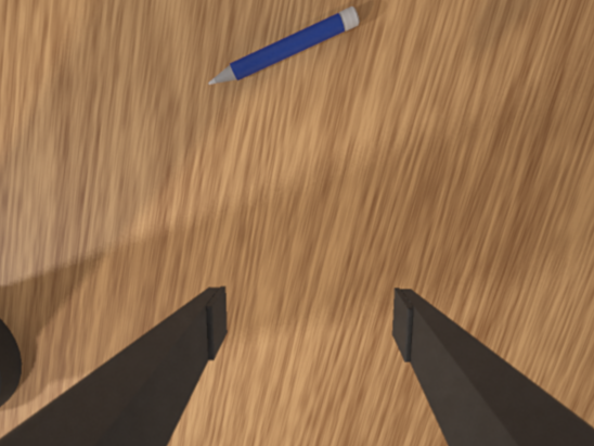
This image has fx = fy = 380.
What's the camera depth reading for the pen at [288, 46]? About 20.7 centimetres
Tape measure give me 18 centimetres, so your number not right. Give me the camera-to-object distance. 18 centimetres
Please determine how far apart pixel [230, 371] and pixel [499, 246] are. About 16.6 centimetres
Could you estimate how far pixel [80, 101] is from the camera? About 19.8 centimetres
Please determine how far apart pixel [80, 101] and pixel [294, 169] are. About 11.2 centimetres
